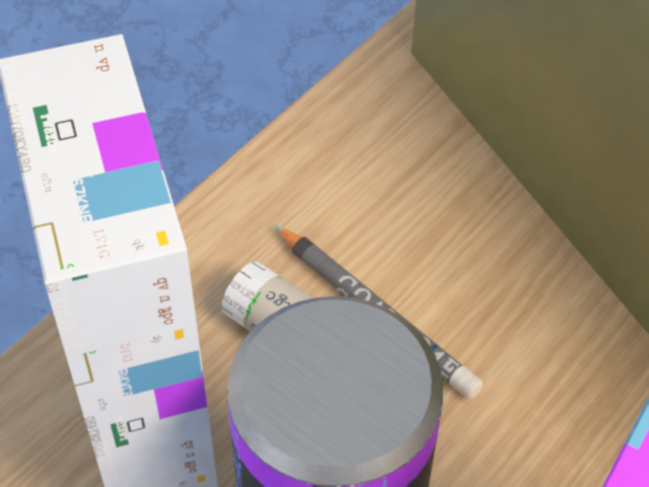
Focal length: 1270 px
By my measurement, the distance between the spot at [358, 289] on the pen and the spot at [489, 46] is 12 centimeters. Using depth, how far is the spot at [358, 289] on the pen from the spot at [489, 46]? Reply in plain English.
The 3D distance between the spot at [358, 289] on the pen and the spot at [489, 46] comes to 12 centimeters.
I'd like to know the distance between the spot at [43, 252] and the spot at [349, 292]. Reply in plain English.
The Euclidean distance from the spot at [43, 252] to the spot at [349, 292] measures 21 centimeters.
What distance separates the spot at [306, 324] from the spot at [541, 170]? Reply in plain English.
Between the spot at [306, 324] and the spot at [541, 170], the distance is 20 centimeters.
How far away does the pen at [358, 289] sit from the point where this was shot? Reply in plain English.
The depth of the pen at [358, 289] is 52.5 centimeters.
